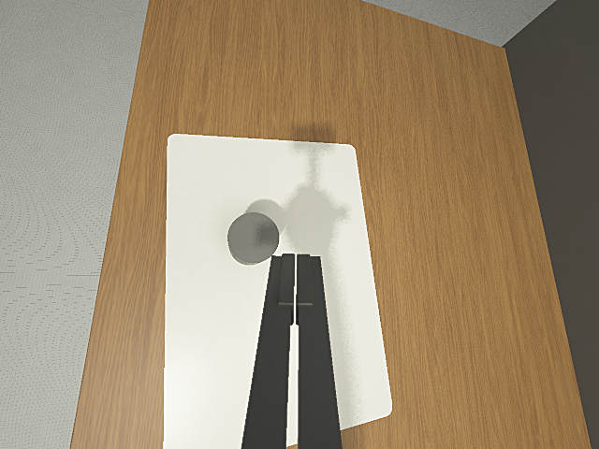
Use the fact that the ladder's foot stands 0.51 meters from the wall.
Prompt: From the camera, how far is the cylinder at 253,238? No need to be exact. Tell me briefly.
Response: 0.28 meters.

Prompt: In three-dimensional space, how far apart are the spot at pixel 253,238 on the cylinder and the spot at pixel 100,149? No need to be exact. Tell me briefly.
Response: Close to 1.27 meters.

